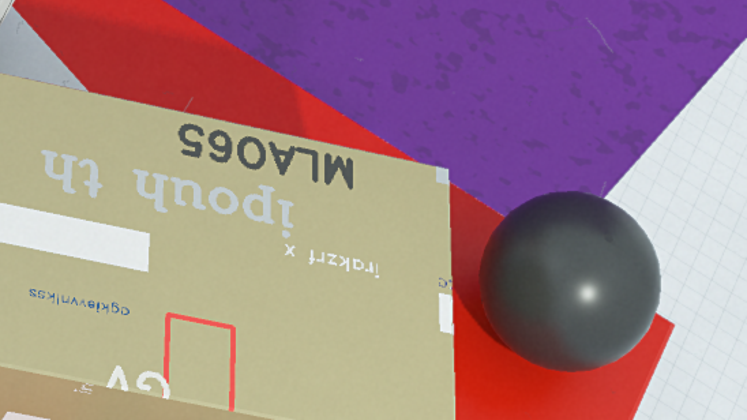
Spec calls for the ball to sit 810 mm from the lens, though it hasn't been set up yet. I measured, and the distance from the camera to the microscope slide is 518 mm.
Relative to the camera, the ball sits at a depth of 952 mm.
